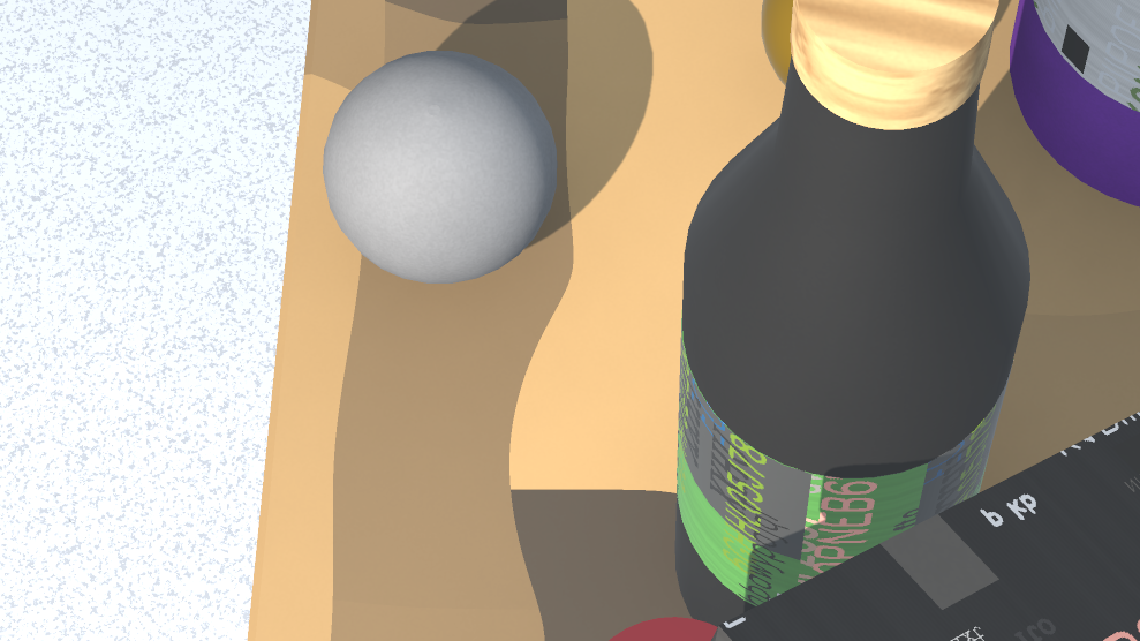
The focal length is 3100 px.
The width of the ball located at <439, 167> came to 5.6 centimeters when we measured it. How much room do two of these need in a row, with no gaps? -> That would be 11.2 centimeters.
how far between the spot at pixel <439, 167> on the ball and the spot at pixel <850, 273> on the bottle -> 19.1 centimeters
